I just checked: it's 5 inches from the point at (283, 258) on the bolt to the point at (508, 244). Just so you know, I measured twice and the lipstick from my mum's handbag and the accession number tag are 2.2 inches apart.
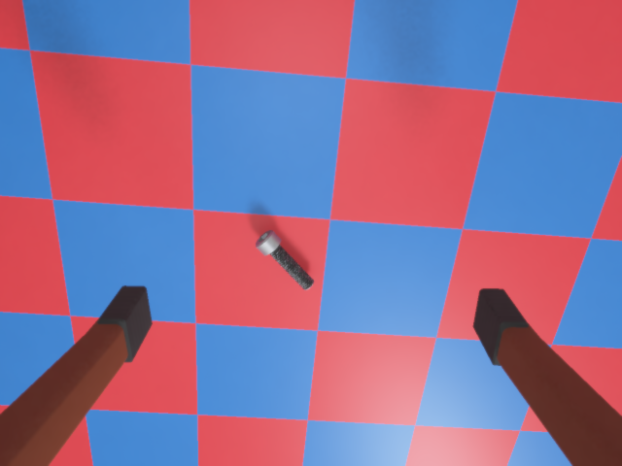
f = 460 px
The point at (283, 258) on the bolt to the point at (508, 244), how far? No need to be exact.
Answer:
5 inches
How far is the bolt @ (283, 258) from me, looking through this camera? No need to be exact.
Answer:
10 inches
